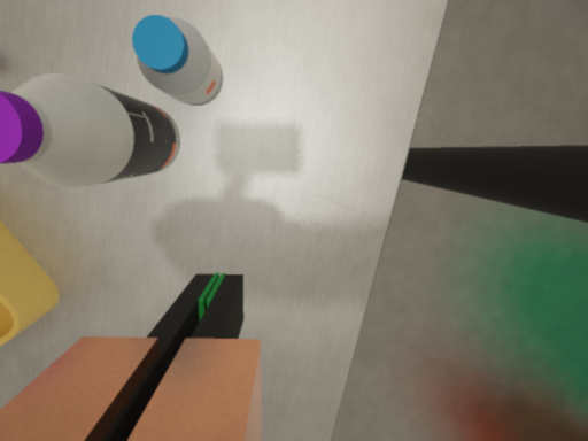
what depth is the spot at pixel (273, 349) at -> 14.1 in
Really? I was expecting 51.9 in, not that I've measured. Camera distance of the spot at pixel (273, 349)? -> 14.1 in
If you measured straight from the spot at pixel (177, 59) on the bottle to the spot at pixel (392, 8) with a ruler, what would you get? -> 7.9 in
